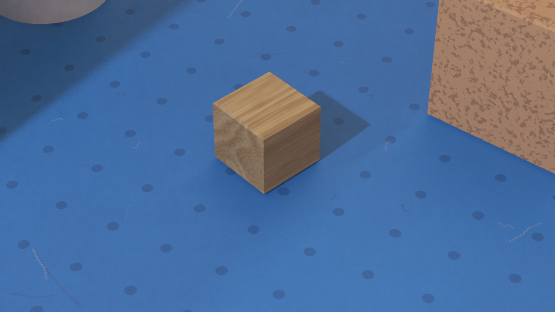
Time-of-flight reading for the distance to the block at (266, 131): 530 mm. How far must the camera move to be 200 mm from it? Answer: 330 mm.
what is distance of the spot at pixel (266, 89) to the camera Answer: 551 mm.
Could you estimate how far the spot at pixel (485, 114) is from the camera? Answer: 565 mm.
